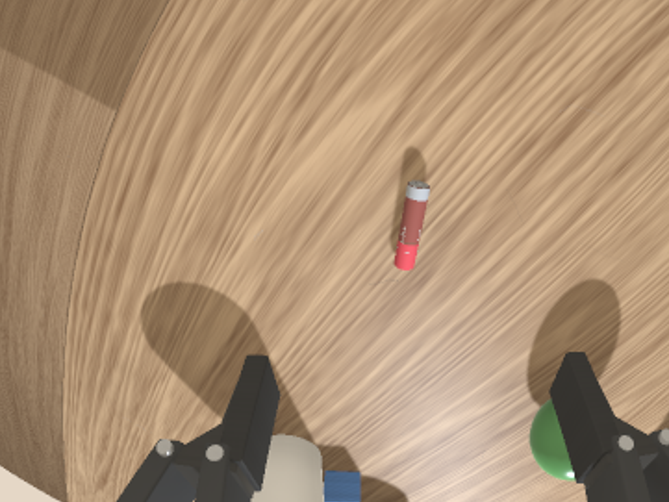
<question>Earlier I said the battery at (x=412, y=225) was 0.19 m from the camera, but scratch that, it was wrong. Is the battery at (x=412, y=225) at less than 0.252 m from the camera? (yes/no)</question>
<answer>Yes</answer>
